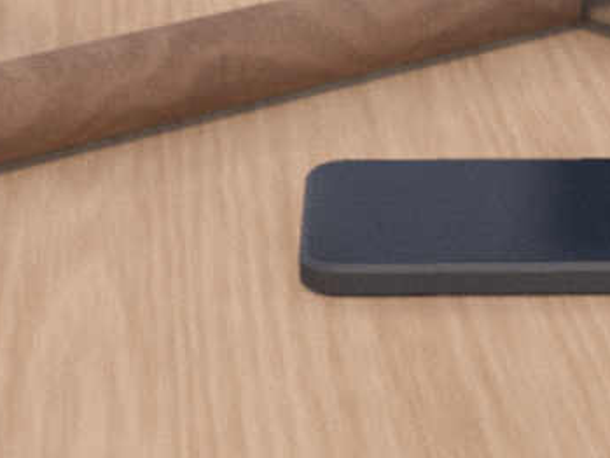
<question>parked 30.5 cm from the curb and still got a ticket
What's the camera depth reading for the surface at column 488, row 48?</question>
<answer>81.1 cm, roughly.</answer>
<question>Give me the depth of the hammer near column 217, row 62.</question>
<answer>About 74.5 cm.</answer>
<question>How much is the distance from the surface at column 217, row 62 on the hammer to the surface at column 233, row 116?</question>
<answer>roughly 1.9 cm</answer>
